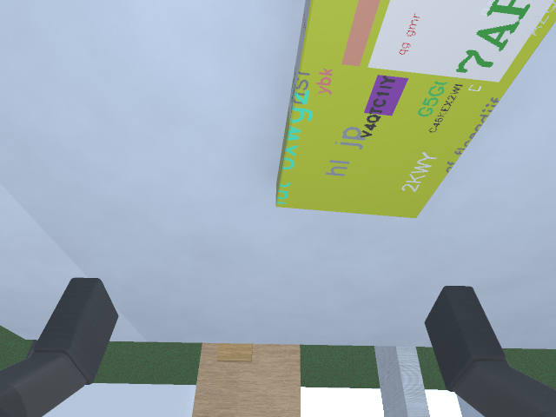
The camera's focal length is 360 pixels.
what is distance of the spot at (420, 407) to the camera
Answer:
I'd say 179cm.
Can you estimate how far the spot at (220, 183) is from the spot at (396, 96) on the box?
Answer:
About 12.8cm apart.
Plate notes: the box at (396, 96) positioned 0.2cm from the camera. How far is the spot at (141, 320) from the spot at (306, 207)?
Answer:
About 32.7cm.
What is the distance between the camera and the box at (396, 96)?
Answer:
About 16.2cm, going by the photo. Is 0.2cm a typo?
